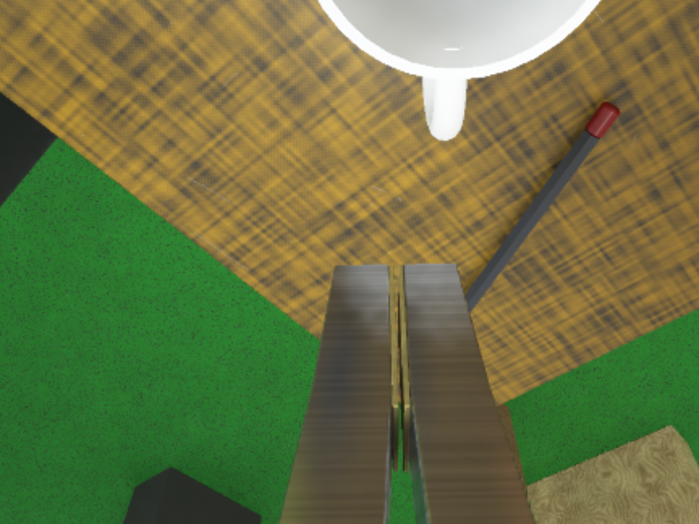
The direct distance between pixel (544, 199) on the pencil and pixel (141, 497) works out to 74 inches.
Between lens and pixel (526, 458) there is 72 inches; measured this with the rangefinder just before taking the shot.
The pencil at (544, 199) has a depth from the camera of 11 inches.
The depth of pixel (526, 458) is 72 inches.
